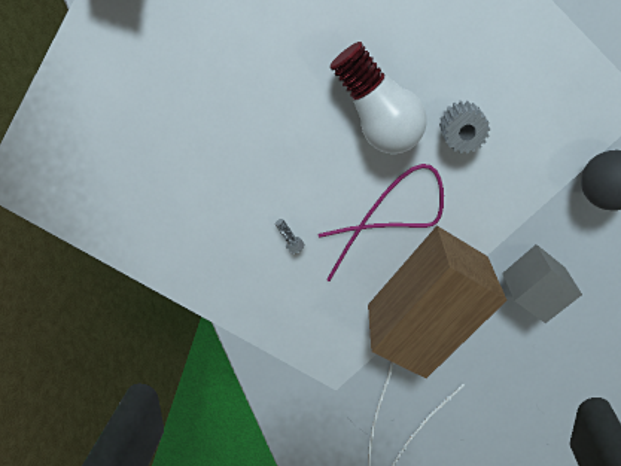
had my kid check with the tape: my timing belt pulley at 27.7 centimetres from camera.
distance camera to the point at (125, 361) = 95.7 centimetres
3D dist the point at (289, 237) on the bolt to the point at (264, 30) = 15.1 centimetres
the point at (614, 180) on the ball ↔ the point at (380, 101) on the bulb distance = 16.8 centimetres
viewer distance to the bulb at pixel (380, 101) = 33.3 centimetres
